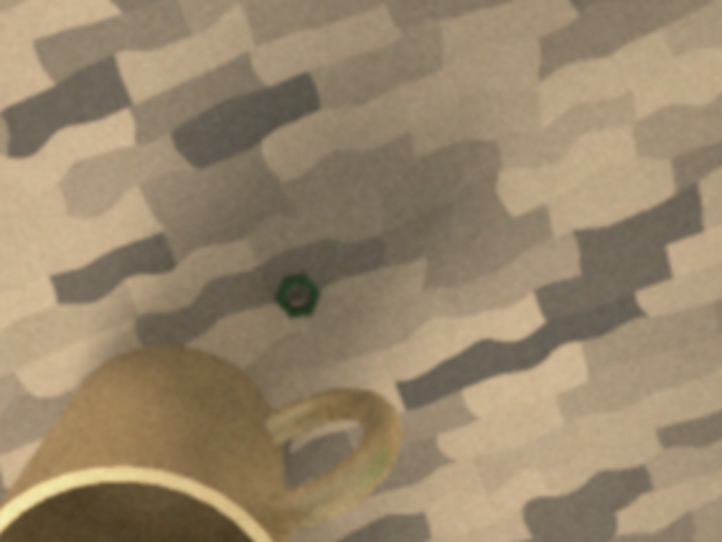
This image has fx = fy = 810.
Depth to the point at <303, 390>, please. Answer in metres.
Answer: 0.268
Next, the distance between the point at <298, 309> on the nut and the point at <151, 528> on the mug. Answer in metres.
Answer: 0.092
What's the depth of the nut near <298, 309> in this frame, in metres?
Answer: 0.258
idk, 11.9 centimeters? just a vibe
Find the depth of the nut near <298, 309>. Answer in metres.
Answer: 0.258
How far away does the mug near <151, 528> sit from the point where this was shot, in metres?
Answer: 0.264
